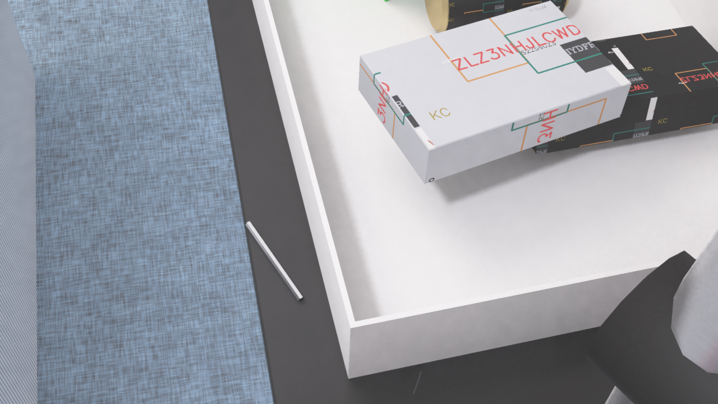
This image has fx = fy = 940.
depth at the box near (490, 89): 0.71 m
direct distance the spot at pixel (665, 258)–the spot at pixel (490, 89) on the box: 0.19 m
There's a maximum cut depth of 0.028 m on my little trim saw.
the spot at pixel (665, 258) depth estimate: 0.73 m
